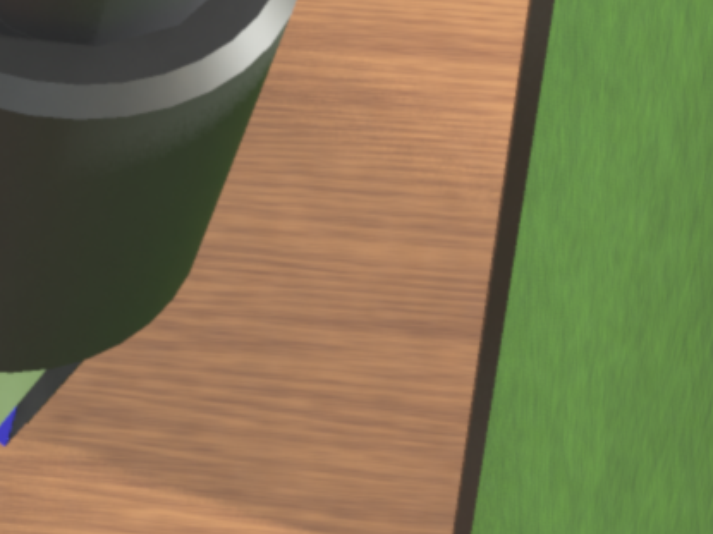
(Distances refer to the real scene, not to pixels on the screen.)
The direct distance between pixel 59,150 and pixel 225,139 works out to 3 centimeters.
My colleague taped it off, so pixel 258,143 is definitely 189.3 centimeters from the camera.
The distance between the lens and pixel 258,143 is 189.3 centimeters.
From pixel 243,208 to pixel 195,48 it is 159.6 centimeters.
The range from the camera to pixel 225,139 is 26.4 centimeters.
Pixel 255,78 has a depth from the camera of 25.5 centimeters.
